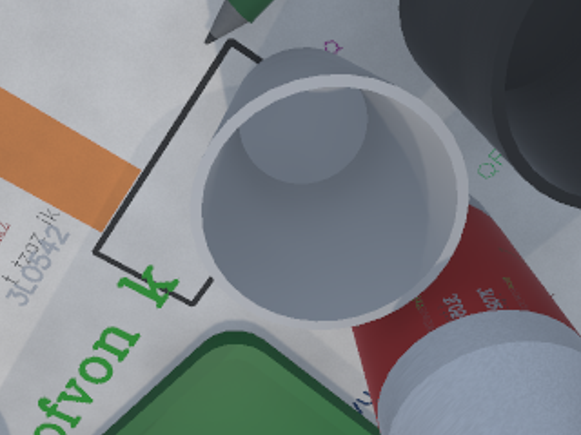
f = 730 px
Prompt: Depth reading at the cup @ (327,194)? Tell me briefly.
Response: The cup @ (327,194) sits about 26.1 centimeters away.

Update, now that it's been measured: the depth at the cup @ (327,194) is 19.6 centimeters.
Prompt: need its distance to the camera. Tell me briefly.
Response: Depth: 19.6 centimeters.

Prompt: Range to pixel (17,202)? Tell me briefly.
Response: 20.1 centimeters.

